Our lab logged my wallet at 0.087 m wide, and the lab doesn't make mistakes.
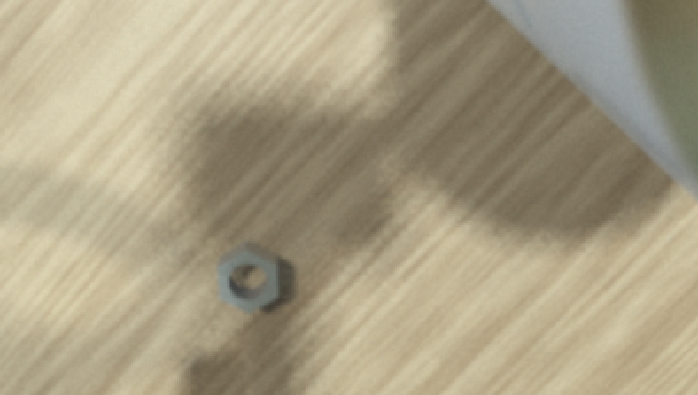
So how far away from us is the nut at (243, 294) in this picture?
0.193 m.
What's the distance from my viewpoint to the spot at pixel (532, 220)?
0.195 m.
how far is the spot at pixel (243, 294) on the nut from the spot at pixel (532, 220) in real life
0.049 m.
